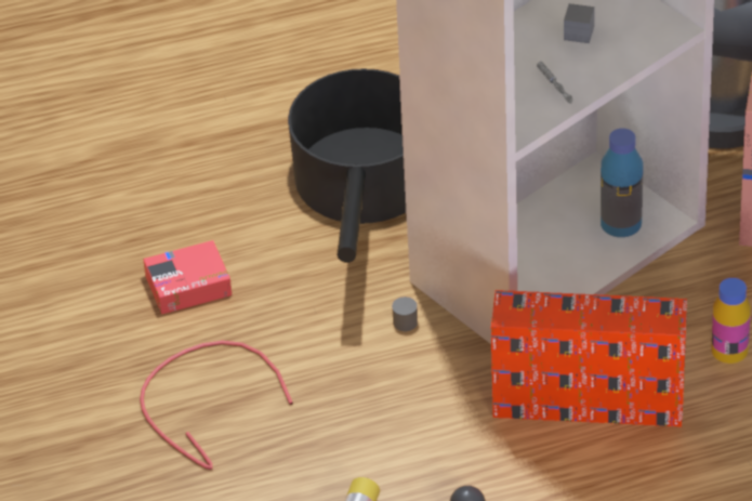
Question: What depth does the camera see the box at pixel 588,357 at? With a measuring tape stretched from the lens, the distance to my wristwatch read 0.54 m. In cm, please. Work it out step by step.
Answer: Real size: about 21.1 cm
Opposite edges: (491, 353), (684, 362)
Size in the image = sqrt((684 - 491)^2 + (362 - 353)^2) = 193 px
Focal length: about 3430 px
Distance from the camera = focal length * real size / size in the image = 3430 * 21.1 / 193 = 375.0 cm
